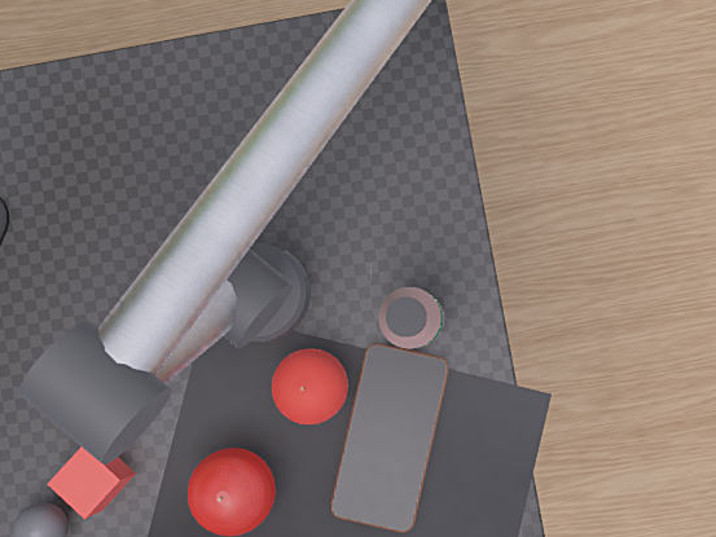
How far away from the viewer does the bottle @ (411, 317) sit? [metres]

0.821

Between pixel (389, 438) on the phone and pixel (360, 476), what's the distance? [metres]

0.04

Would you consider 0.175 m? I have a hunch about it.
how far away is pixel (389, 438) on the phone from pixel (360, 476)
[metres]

0.04

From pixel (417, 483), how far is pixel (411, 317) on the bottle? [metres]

0.186

